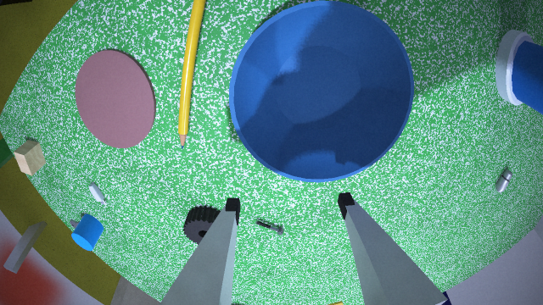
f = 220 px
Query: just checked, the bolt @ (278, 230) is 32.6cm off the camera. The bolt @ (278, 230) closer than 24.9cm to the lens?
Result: no
